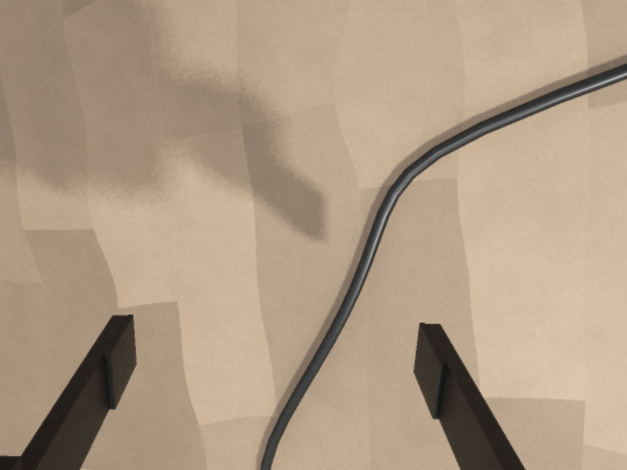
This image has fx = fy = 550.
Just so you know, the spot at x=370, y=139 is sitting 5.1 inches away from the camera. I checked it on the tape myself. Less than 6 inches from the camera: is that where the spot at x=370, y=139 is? yes
